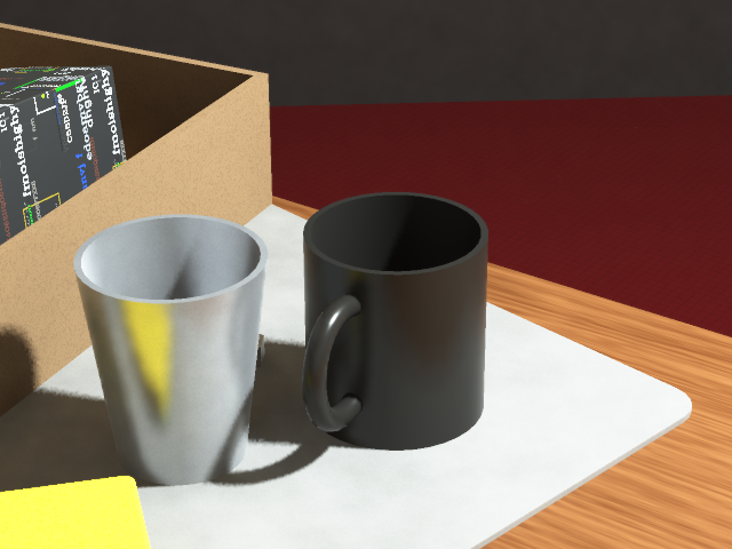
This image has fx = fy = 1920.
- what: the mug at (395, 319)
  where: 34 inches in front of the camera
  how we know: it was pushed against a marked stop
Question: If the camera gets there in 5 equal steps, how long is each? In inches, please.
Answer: 6.8

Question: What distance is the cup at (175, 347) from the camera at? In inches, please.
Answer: 32.5

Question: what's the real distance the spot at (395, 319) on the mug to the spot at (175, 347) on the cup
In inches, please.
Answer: 4

